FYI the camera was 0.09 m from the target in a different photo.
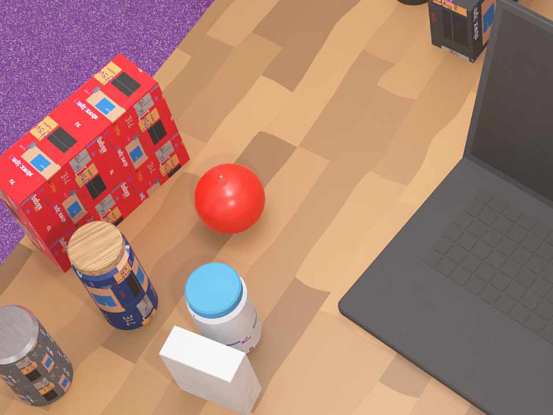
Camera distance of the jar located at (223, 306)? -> about 1.22 m
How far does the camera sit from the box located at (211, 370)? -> about 1.2 m
